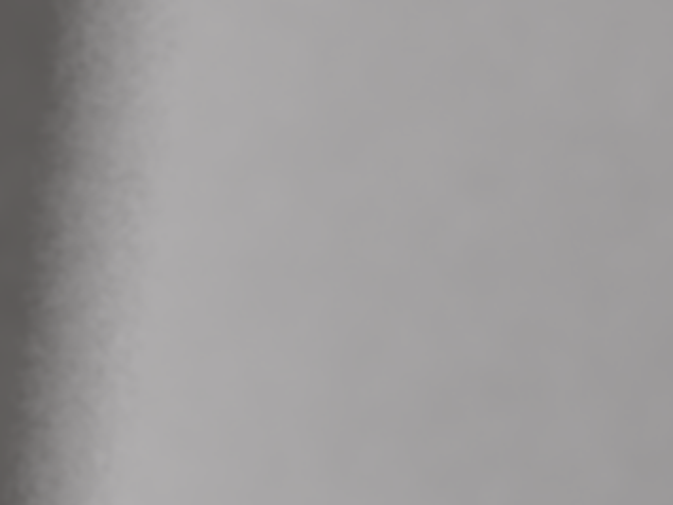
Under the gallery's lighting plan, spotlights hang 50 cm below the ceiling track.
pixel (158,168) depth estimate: 13.9 cm
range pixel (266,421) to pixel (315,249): 2.1 cm
